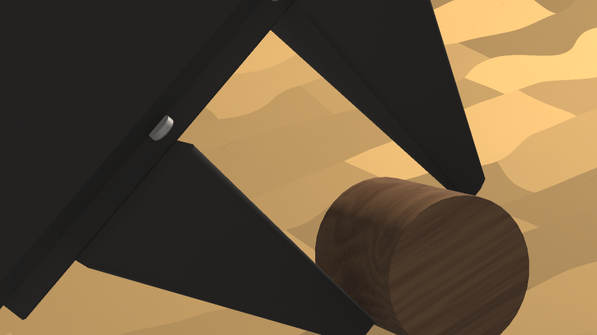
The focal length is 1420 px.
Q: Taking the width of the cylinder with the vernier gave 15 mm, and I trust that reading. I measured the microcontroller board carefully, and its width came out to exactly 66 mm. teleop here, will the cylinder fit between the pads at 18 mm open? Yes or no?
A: Yes
